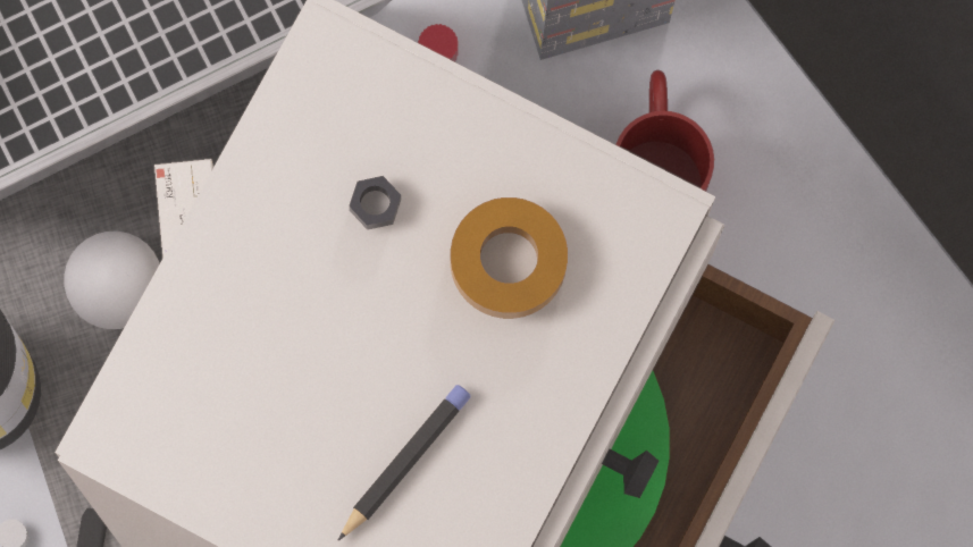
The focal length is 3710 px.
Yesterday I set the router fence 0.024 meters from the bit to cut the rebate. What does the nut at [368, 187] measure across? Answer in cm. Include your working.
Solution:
Distance ~ 205.6 cm
Opposite edges: (349, 208), (400, 197)
Apparent size = sqrt((400 - 349)**2 + (208 - 197)**2) = 52 px
Real size = distance * apparent size / focal length = 205.6 * 52 / 3710 = 2.9 cm
